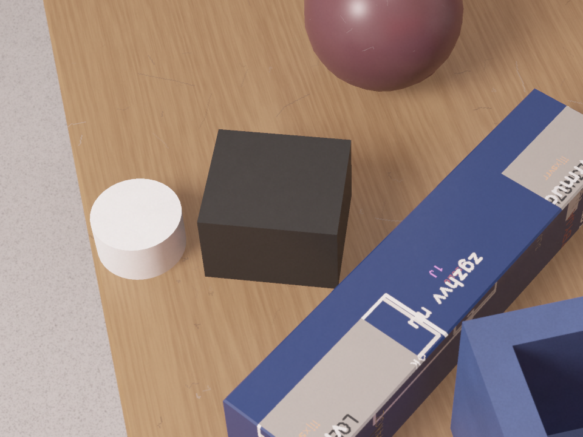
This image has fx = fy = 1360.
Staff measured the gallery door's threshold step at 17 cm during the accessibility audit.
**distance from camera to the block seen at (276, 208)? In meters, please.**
0.554 m or so.

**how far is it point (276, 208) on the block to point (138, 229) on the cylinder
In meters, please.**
Approximately 0.061 m.

